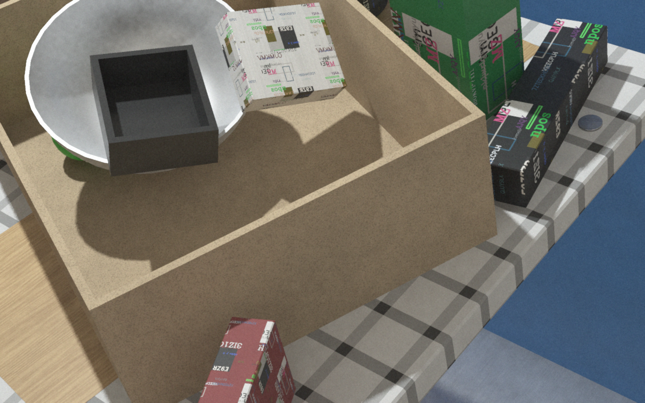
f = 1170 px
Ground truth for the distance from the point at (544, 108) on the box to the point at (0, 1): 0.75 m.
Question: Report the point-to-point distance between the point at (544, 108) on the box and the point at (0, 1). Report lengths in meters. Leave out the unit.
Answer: 0.75

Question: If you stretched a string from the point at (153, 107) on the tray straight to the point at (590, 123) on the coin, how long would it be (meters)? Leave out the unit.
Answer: 0.41

